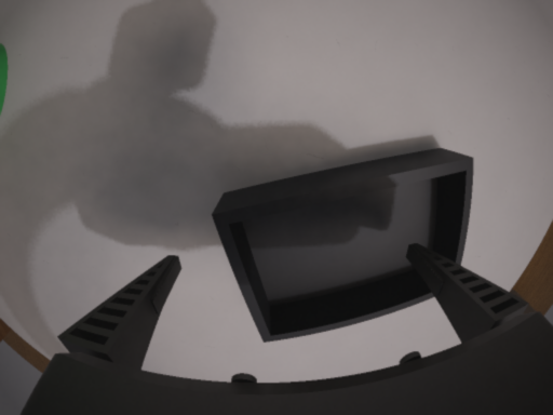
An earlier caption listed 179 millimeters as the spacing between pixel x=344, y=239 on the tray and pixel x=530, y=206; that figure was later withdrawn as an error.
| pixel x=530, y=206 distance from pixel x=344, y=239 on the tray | 194 millimeters |
